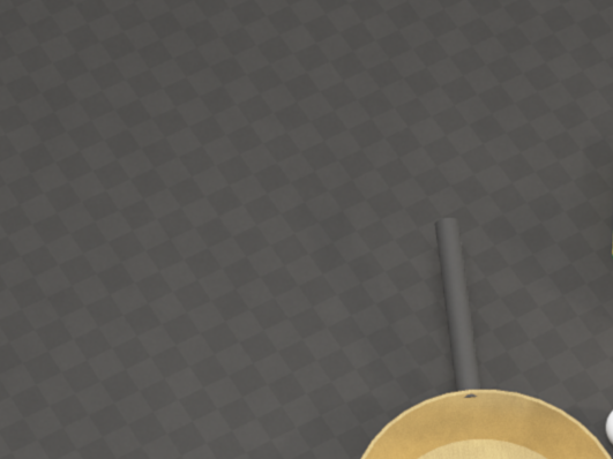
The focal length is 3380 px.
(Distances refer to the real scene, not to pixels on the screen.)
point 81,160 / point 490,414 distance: 0.5 meters
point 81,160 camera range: 3.2 meters
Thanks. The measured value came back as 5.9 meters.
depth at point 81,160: 5.9 meters
